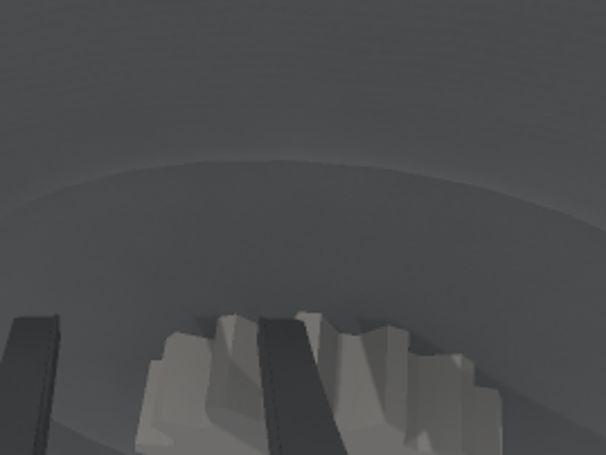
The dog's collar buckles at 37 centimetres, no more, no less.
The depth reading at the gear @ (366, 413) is 14.3 centimetres.
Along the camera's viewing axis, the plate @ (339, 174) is 11.7 centimetres out.
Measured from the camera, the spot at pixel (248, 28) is 8.5 centimetres away.
